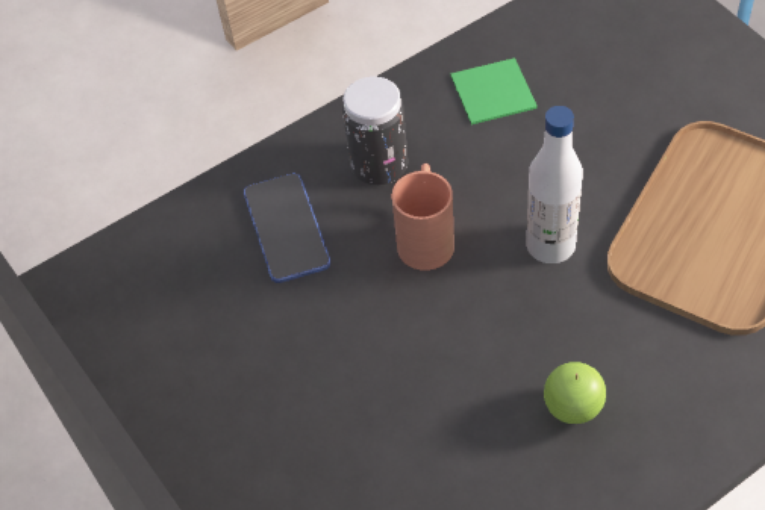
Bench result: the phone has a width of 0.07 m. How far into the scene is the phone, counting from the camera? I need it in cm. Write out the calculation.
Physical size = 7.0 cm (given)
Edges: (257, 237), (313, 219)
Apparent size = sqrt((313 - 257)^2 + (237 - 219)^2) = 59 px
Focal length: about 1270 px
Depth = focal length * physical size / apparent size = 1270 * 7.0 / 59 = 150.7 cm
